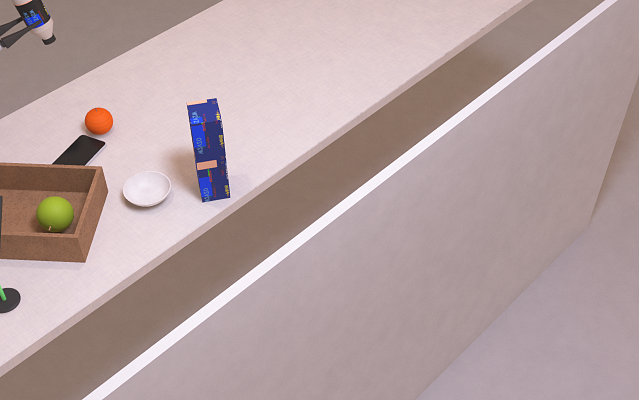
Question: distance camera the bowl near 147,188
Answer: About 1.82 meters

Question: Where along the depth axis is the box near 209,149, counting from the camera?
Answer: About 1.7 meters

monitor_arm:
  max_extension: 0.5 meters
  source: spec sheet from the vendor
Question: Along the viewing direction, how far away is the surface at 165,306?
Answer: About 2.52 meters

